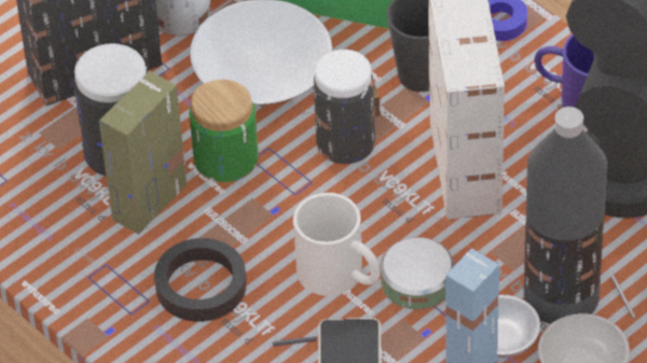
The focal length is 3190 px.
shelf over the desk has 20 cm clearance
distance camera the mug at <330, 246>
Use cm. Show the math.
Real size ≈ 11.6 cm
Edges: (314, 195), (344, 292)
Apparent size = √((344 − 314)² + (292 − 195)²) = 102 px
Depth = focal length × real size ÷ apparent size = 3190 × 11.6 ÷ 102 = 362.8 cm
